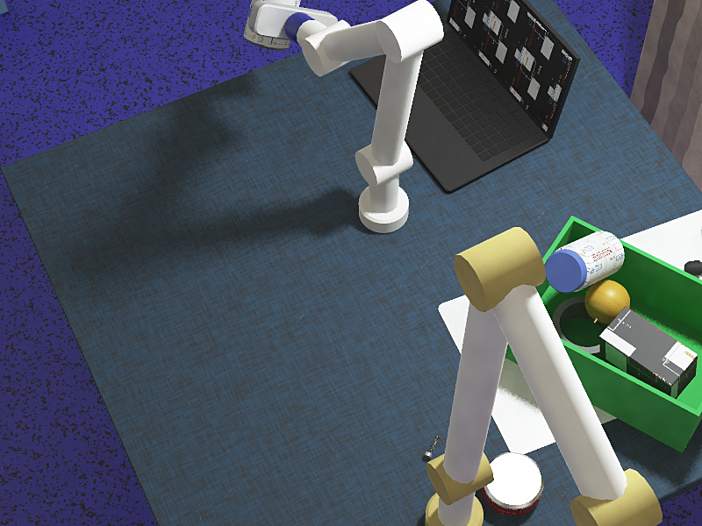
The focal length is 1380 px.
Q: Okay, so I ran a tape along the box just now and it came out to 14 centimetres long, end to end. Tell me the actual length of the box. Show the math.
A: Actual span: about 14.0 cm (given)
There's nothing to calculate: the length is 14.0 cm.
